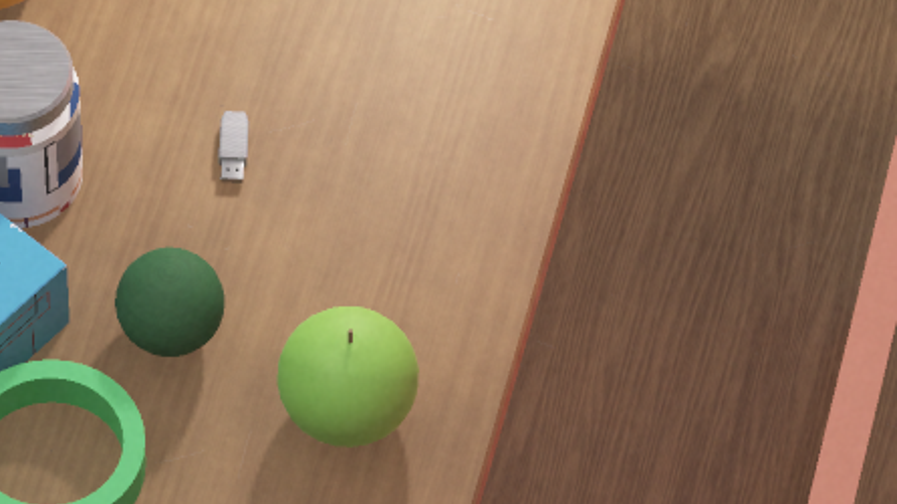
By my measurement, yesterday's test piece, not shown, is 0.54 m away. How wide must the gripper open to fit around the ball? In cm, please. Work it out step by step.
Depth ≈ 218.7 cm
Endpoints: (115, 302), (222, 302)
Apparent size = 222 - 115 = 107 px
Focal length ≈ 4260 px
Real size = depth * apparent size / focal length = 218.7 * 107 / 4260 = 5.5 cm
